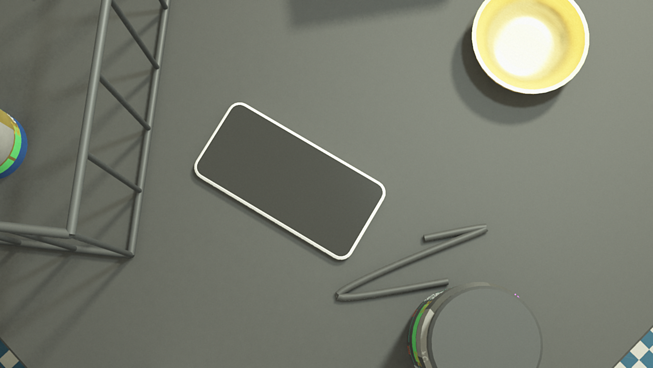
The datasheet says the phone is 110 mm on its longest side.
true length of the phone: 110 mm
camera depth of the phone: 536 mm
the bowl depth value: 552 mm
